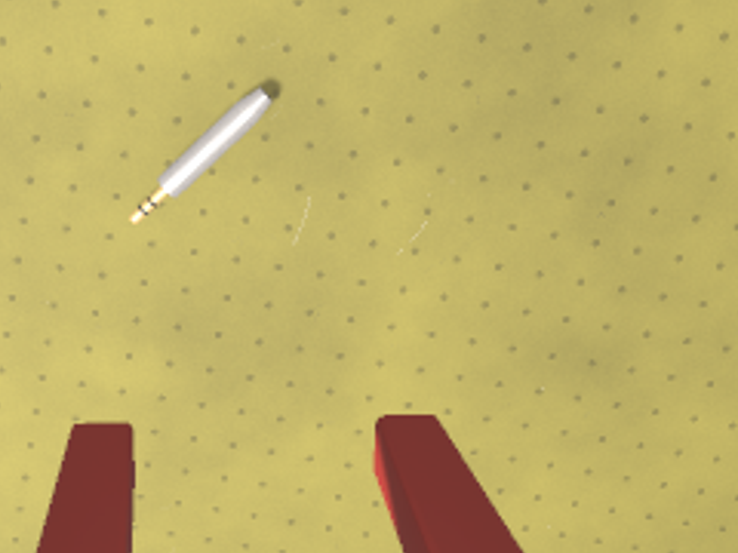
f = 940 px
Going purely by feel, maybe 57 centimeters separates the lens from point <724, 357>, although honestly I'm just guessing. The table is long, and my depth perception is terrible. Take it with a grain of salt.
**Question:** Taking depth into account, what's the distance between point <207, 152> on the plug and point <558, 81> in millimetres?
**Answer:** 97

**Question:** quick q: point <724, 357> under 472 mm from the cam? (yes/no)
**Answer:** Yes.

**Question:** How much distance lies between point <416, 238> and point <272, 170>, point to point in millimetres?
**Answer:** 47

